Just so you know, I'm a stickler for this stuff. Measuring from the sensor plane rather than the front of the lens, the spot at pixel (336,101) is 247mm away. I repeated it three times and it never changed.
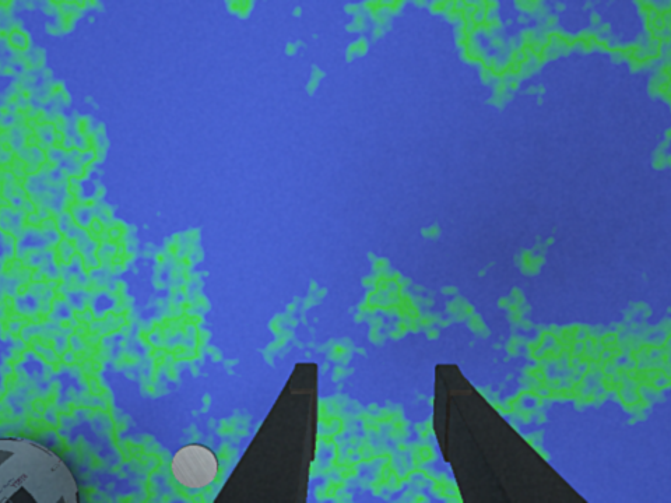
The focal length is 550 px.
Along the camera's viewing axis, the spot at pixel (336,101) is 247mm out.
